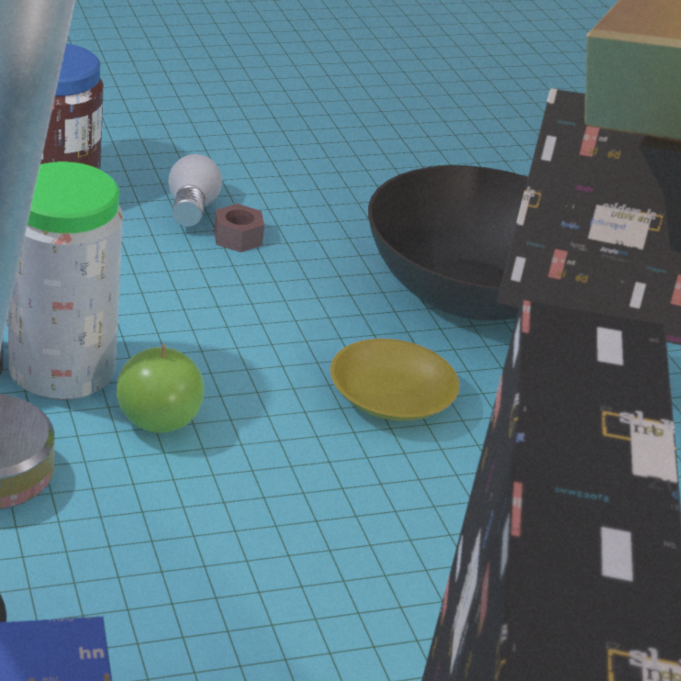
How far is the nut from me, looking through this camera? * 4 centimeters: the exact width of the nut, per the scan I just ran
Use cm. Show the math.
Actual size ≈ 4.0 cm (as stated)
Edges: (214, 228), (263, 228)
Apparent size = 263 − 214 = 49 px
Focal length ≈ 1410 px
Depth = focal length × actual size ÷ apparent size = 1410 × 4.0 ÷ 49 = 115.1 cm
